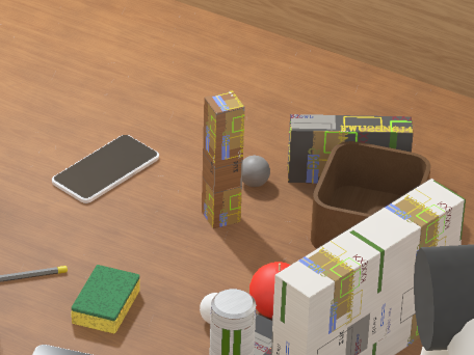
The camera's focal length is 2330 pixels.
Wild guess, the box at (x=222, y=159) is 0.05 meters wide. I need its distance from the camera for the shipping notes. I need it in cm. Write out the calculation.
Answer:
Physical size ≈ 5.1 cm
Edge pixels: (203, 158), (243, 159)
Apparent size = √((243 − 203)² + (159 − 158)²) = 40 px
Distance from the camera = focal length × physical size / apparent size = 2330 × 5.1 / 40 = 297.1 cm
